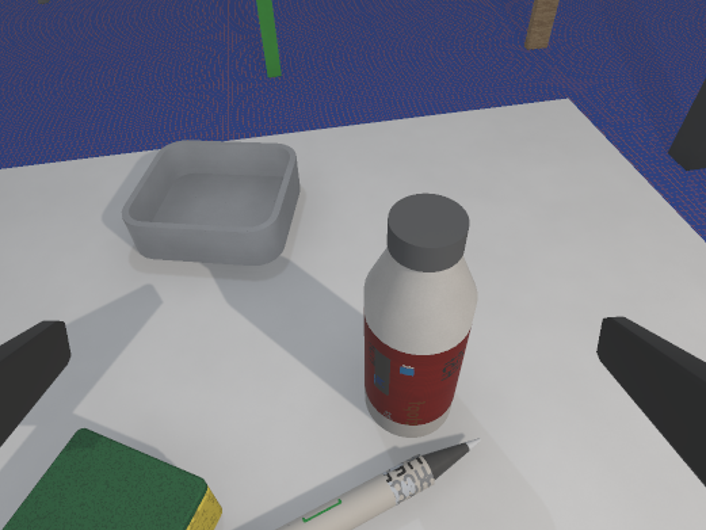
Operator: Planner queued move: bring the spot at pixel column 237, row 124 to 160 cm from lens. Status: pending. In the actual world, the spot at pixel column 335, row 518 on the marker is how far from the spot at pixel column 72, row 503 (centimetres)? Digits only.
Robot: 11.4
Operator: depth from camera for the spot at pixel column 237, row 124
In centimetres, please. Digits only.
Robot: 182.4
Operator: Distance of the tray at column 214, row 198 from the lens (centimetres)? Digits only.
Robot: 40.3
